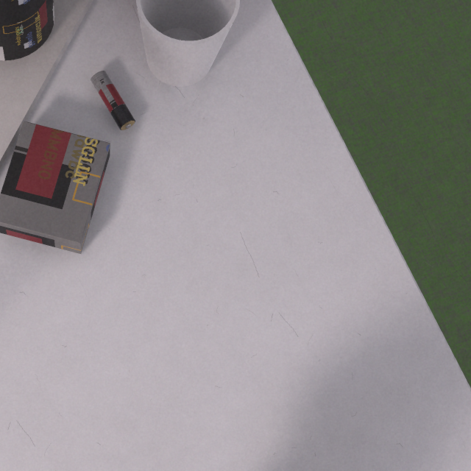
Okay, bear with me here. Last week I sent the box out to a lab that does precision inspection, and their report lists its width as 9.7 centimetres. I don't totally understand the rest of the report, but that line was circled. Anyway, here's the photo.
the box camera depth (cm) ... 122.4
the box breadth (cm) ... 9.7
